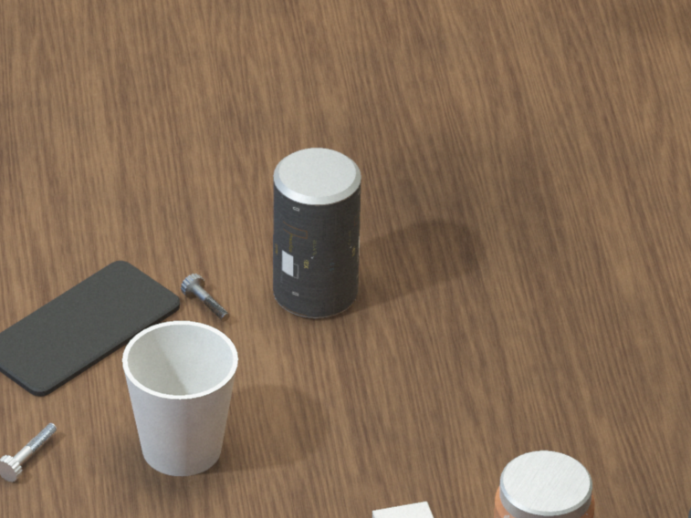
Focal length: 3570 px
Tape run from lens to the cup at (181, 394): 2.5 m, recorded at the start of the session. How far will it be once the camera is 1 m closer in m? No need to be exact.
1.5 m
